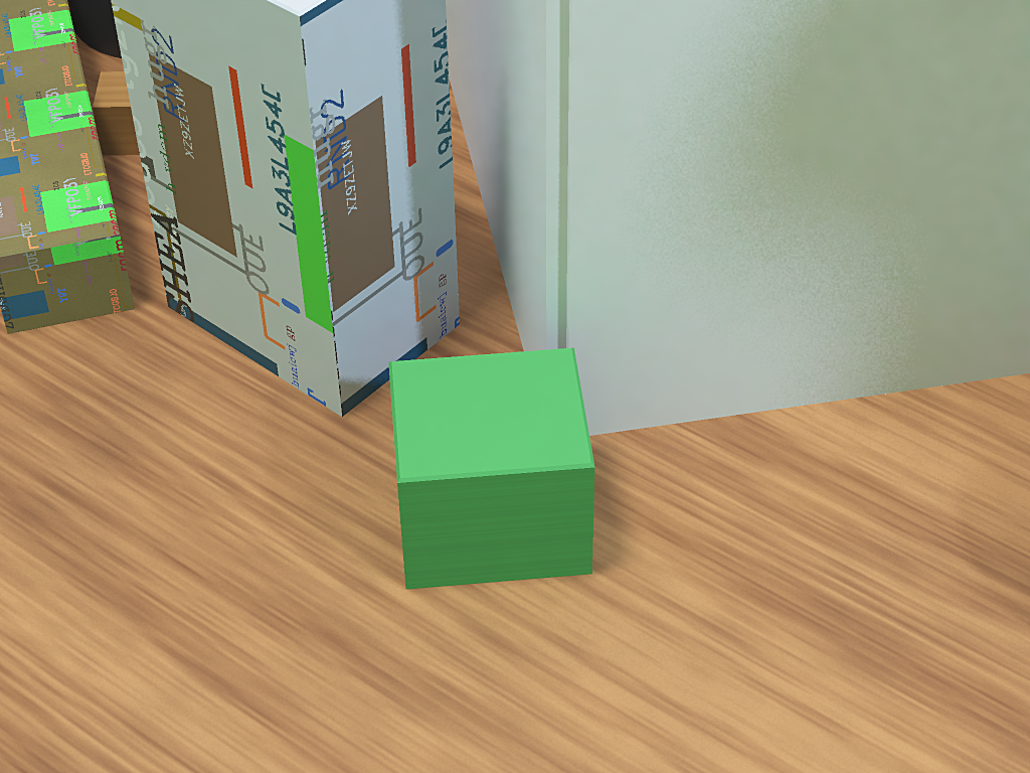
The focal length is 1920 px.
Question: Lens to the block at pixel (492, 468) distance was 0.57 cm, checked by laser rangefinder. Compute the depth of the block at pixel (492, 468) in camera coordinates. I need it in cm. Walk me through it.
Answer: 0.57 cm can't be right, so I'll go by the picture.
True size ≈ 5.8 cm
Opposite edges: (396, 475), (593, 459)
Size in the image = √((593 - 396)² + (475 - 459)²) = 198 px
Distance = focal length · true size / size in the image = 1920 · 5.8 / 198 = 56.2 cm
